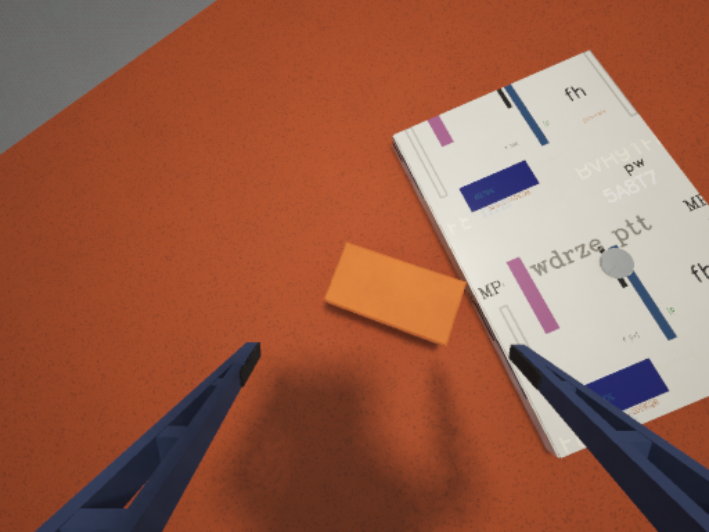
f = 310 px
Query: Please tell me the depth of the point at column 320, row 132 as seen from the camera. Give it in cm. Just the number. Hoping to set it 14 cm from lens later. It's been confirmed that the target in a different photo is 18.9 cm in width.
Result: 25.8
